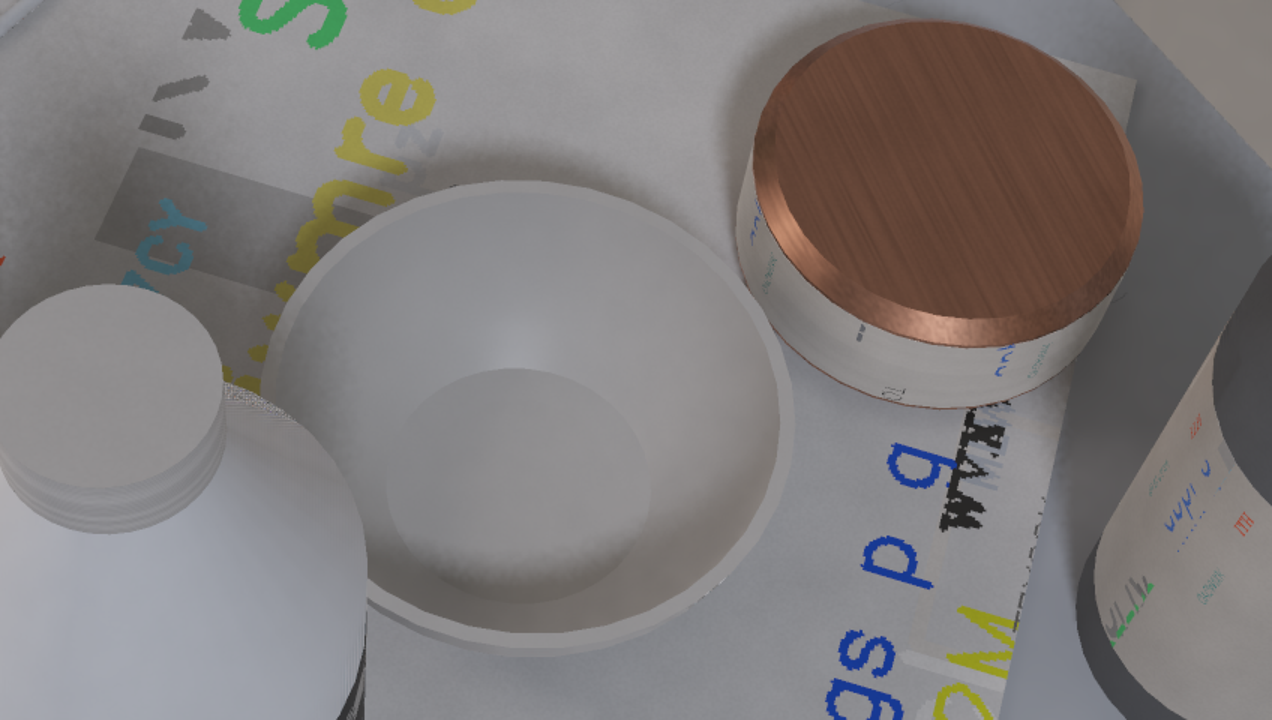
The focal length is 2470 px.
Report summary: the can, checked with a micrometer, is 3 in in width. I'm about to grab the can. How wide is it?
3 in wide.
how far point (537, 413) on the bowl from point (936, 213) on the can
It comes to 3 in.
